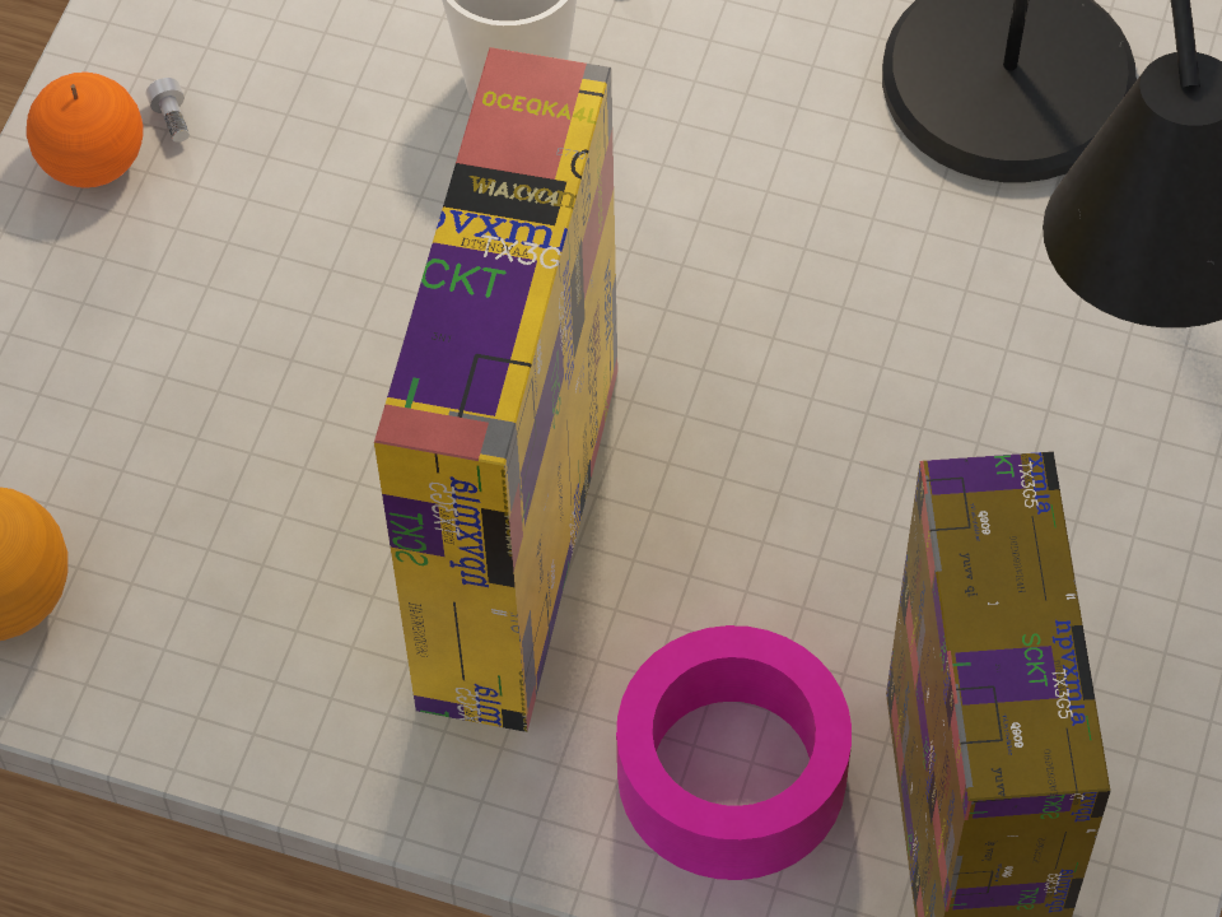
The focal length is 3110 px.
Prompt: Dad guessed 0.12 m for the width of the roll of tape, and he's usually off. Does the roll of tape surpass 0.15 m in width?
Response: No.

